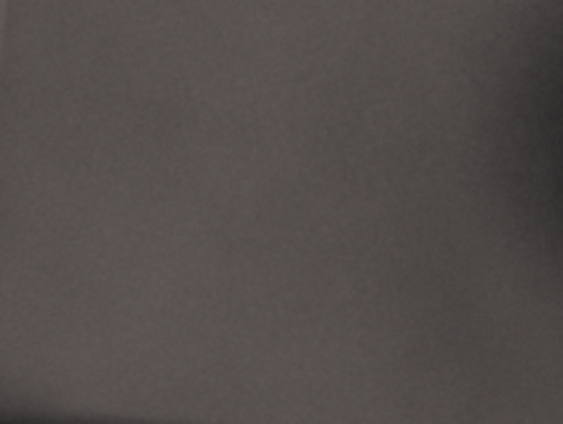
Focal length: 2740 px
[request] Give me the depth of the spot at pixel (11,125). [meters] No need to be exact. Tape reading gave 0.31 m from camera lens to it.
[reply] 0.31 m from the camera.
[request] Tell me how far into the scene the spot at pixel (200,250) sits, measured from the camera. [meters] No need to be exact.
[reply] 0.31 m from the camera.
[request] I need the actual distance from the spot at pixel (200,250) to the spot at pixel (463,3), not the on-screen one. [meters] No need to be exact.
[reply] Straight line: 0.04 m.
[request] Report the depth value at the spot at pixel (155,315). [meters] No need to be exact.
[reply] Depth: 0.31 m.
